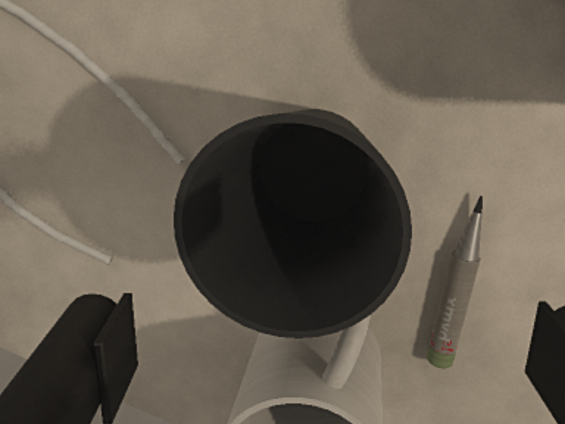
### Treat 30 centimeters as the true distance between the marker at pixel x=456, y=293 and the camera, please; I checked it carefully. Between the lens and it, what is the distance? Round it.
The stated value is 30 centimeters.

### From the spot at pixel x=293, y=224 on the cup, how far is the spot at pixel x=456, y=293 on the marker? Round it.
10 centimeters

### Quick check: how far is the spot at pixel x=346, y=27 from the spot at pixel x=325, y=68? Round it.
It comes to 2 centimeters.

